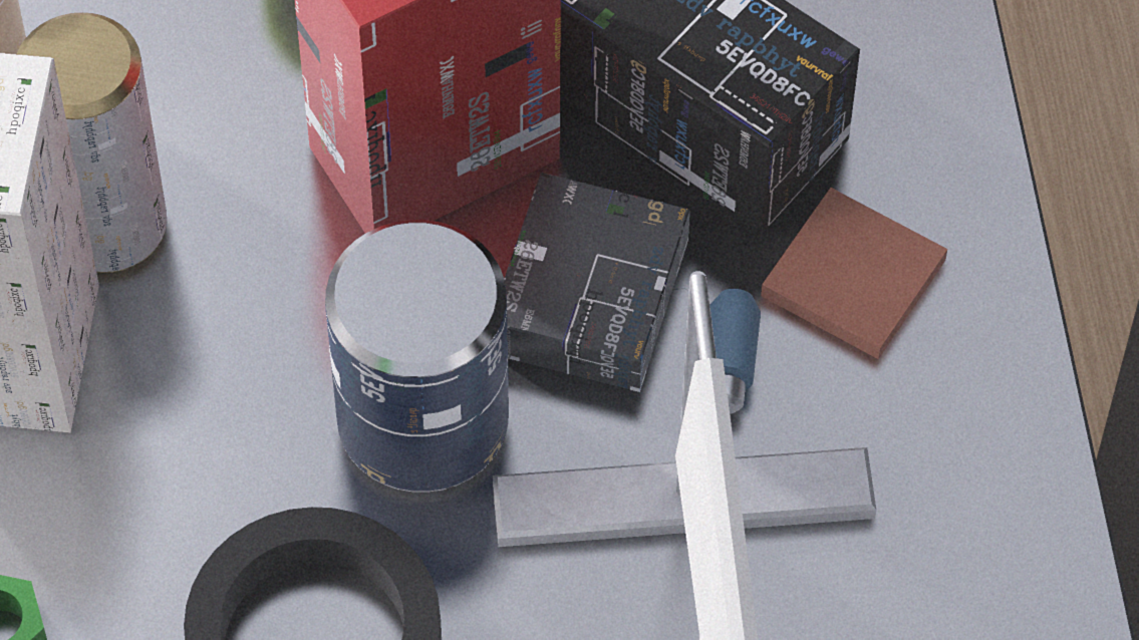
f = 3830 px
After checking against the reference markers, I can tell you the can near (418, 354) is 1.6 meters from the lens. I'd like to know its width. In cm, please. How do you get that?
Distance = 160.0 cm (as stated)
Edges: (330, 358), (507, 353)
Size in pixels = √((507 - 330)² + (358 - 353)²) = 177 px
True size = distance × size in pixels / focal length = 160.0 × 177 / 3830 = 7.4 cm
